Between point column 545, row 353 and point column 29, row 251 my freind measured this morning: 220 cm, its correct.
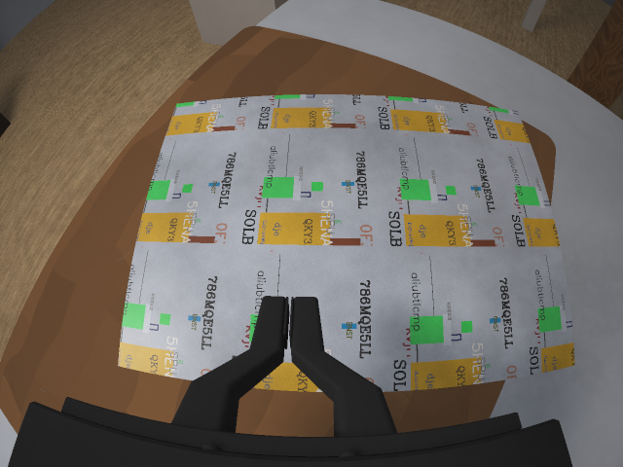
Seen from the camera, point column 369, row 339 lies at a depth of 23 cm.
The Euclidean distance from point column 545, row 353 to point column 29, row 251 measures 220 cm.
